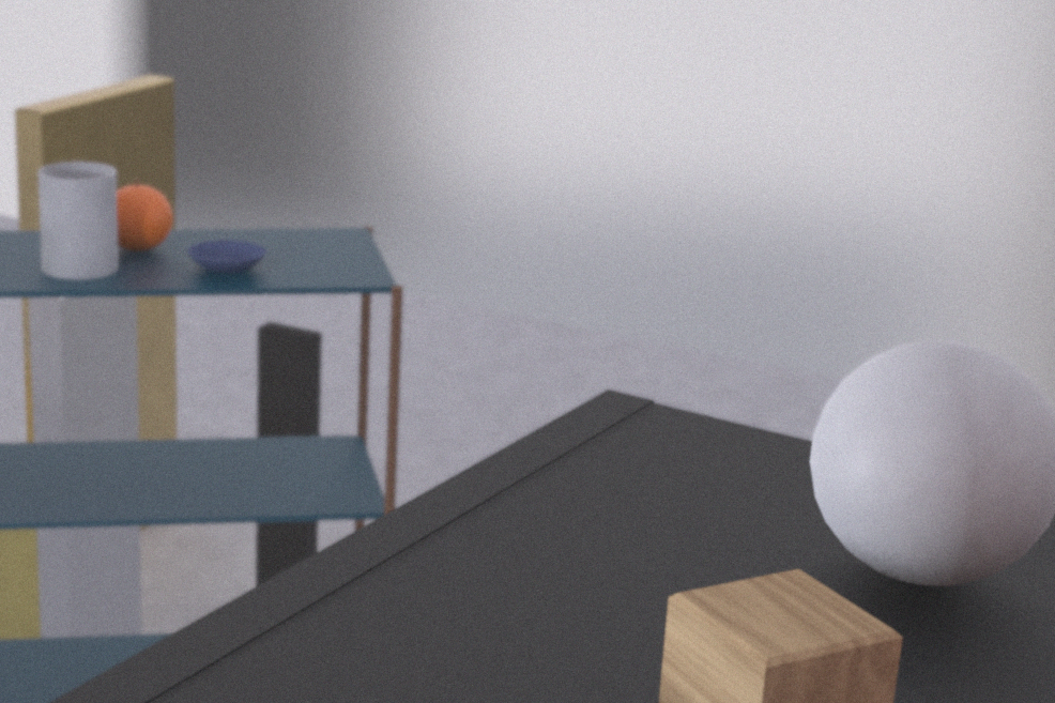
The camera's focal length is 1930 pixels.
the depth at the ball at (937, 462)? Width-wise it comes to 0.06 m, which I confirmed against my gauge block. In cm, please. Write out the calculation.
Actual size ≈ 6.0 cm (your figure)
Edges: (841, 382), (1033, 543)
Apparent size = √((1033 - 841)² + (543 - 382)²) = 251 px
Depth = focal length × actual size / apparent size = 1930 × 6.0 / 251 = 46.1 cm
